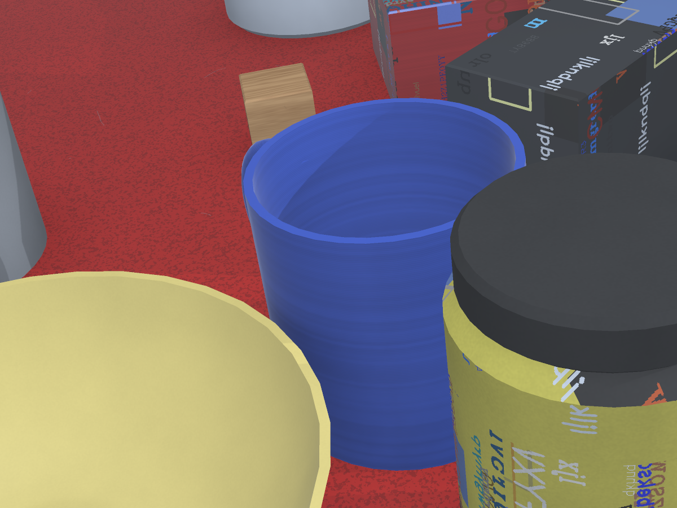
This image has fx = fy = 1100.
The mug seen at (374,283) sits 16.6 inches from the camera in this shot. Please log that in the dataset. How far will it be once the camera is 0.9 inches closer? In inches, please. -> 15.7 inches.
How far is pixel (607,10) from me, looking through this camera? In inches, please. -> 23.9 inches.
